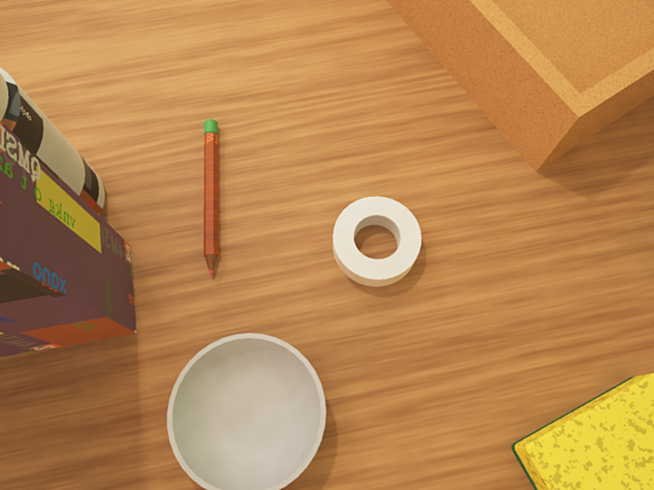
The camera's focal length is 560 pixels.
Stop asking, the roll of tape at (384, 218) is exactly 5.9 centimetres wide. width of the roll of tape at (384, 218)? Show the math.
Actual size ~ 5.9 cm (from the question)
Answer: 5.9 cm
